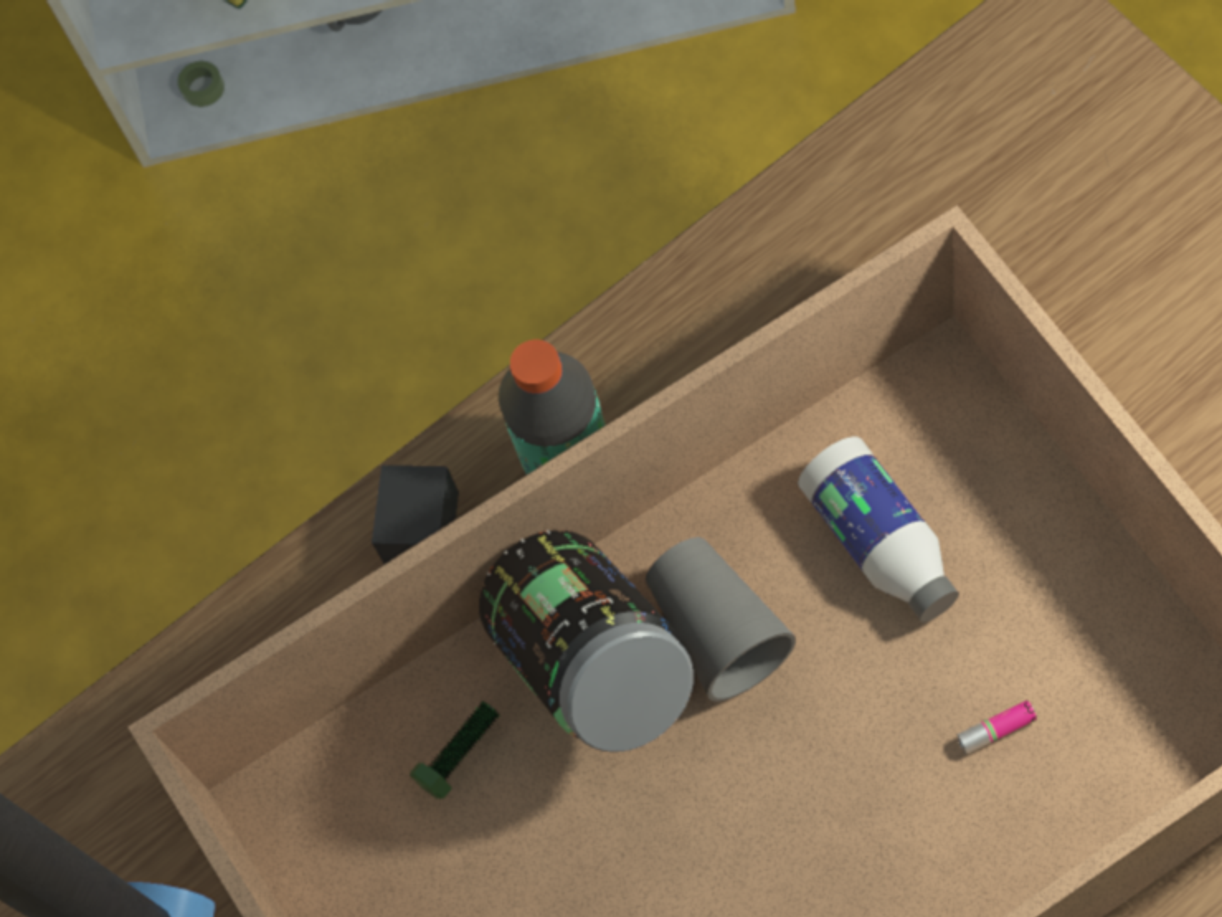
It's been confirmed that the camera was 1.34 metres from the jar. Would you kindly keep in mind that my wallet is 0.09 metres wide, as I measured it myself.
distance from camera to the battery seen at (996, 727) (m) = 1.42
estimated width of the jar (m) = 0.08
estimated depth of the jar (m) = 1.34
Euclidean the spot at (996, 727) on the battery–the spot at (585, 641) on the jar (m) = 0.25
